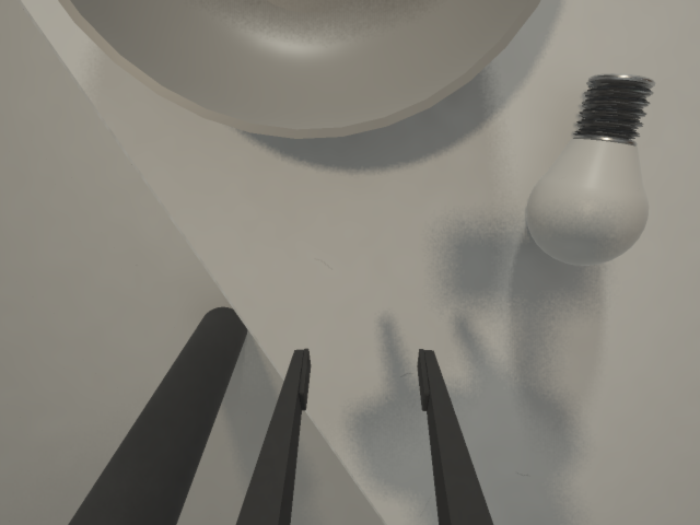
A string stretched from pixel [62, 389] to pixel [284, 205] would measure 35 inches.
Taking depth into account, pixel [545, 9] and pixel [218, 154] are 6 inches apart.
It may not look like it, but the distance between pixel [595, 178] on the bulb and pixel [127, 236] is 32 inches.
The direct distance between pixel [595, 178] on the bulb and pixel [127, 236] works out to 32 inches.
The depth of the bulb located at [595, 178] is 7 inches.
